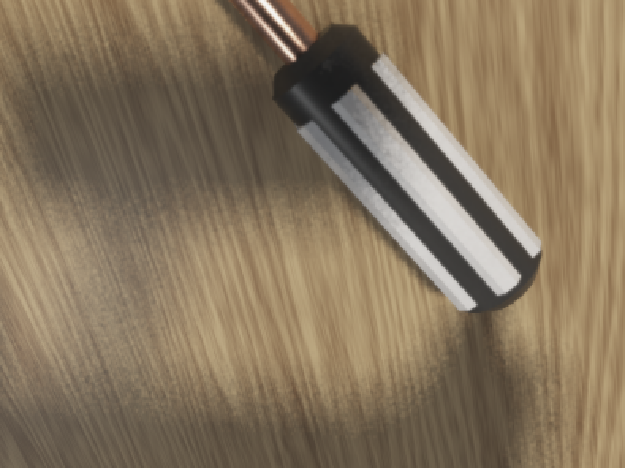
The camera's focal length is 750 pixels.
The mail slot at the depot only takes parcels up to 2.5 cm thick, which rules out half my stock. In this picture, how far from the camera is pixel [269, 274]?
18.5 cm

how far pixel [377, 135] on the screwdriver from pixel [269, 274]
6 cm

